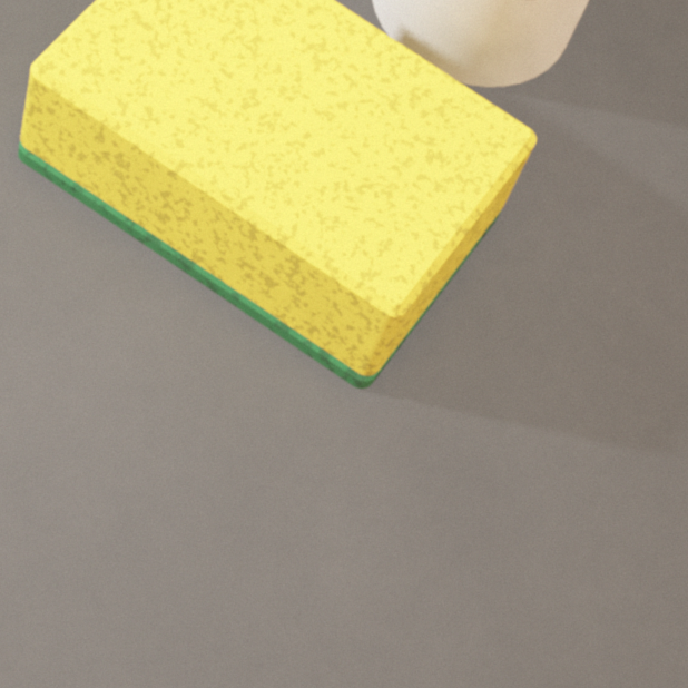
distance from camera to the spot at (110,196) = 55 cm
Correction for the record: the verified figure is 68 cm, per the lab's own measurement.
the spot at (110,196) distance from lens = 68 cm
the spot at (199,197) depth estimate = 65 cm
